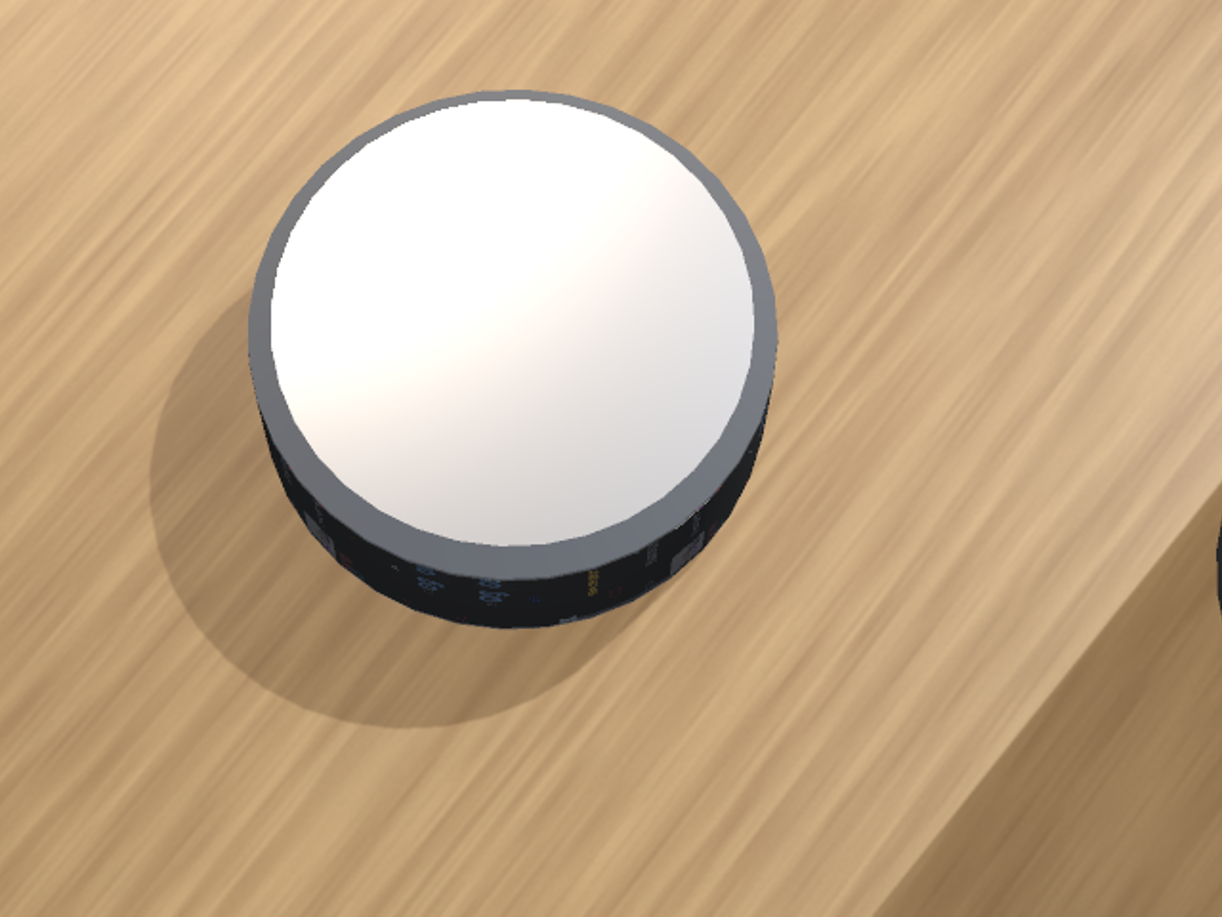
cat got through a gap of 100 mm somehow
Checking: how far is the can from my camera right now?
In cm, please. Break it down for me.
Physical size ≈ 8.3 cm
Endpoints: (260, 410), (773, 307)
Size in pixels = sqrt((773 - 260)^2 + (410 - 307)^2) = 523 px
Focal length ≈ 2930 px
Distance from the camera = focal length * physical size / size in pixels = 2930 * 8.3 / 523 = 46.5 cm
